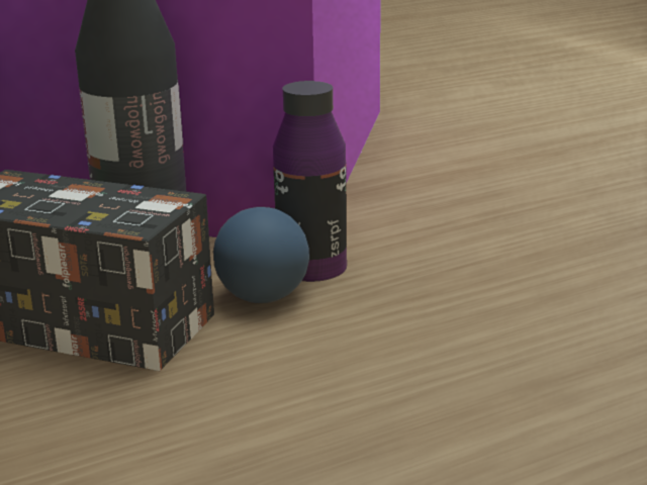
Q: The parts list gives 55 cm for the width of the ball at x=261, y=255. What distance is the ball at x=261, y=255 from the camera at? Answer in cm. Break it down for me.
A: 55 cm can't be right, so I'll go by the picture.
Physical size ≈ 5.5 cm
Opposite edges: (213, 255), (308, 255)
Size in the image = 308 - 213 = 95 px
Focal length ≈ 1050 px
Depth = focal length × physical size / size in the image = 1050 × 5.5 / 95 = 60.8 cm
